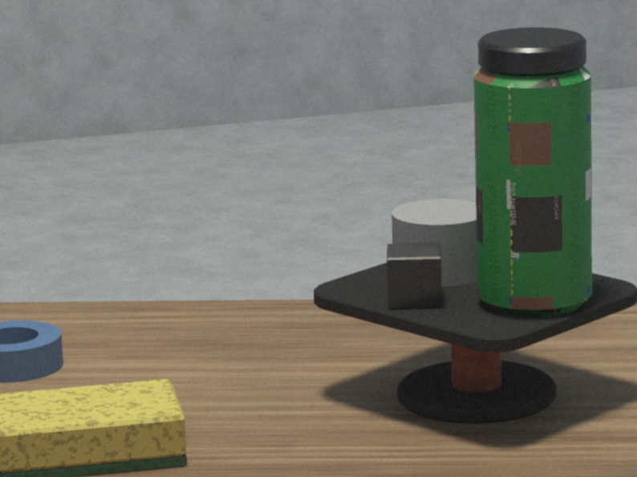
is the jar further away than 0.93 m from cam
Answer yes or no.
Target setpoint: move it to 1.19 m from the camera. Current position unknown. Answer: yes
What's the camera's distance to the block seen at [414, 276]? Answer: about 1.42 m
